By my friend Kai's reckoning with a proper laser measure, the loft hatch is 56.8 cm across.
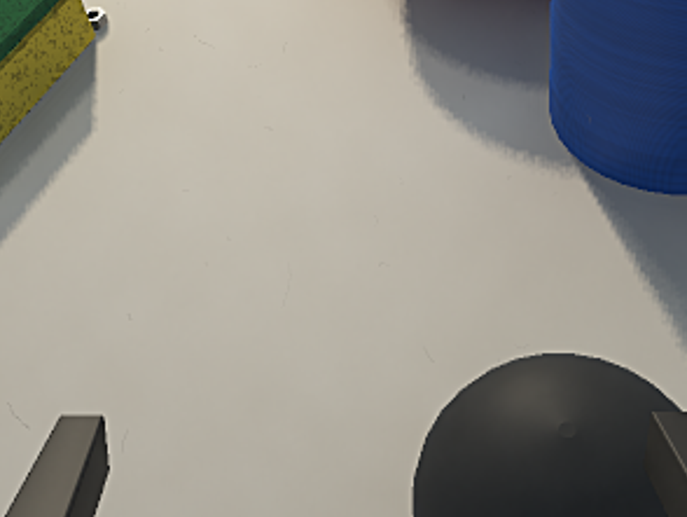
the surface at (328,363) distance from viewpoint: 29.1 cm.
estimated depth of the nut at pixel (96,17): 41.6 cm.
